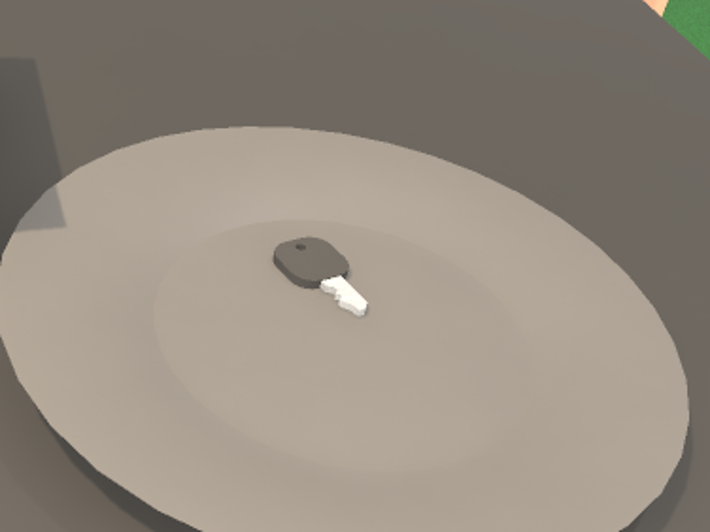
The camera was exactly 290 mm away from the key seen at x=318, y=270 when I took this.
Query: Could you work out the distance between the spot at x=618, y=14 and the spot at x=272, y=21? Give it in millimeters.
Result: 187
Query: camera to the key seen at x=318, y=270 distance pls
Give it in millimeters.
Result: 290
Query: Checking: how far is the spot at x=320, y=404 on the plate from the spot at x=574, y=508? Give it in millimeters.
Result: 63
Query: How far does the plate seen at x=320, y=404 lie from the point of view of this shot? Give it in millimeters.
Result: 251
